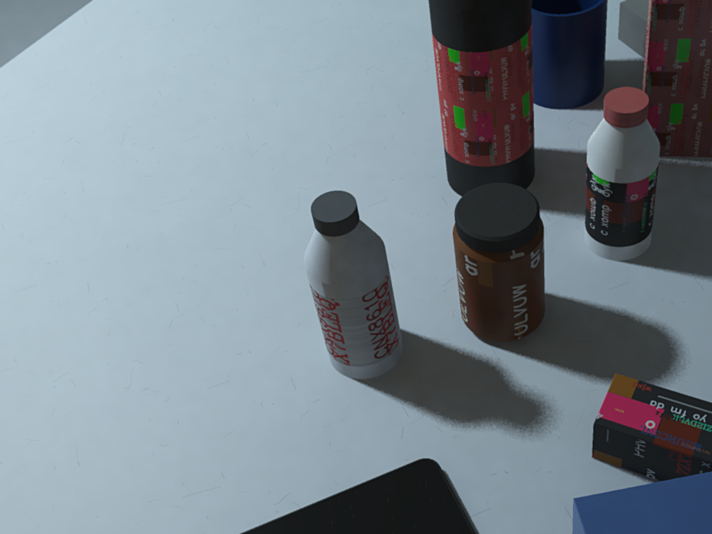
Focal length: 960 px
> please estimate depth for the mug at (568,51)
842 mm.
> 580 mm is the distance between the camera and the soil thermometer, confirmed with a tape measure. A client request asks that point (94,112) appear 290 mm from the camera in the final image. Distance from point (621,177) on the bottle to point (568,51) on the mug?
198 mm.
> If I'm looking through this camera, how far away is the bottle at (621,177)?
689 mm.
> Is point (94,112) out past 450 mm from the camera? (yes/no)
Yes.
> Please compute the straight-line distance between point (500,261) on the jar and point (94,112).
532 mm.
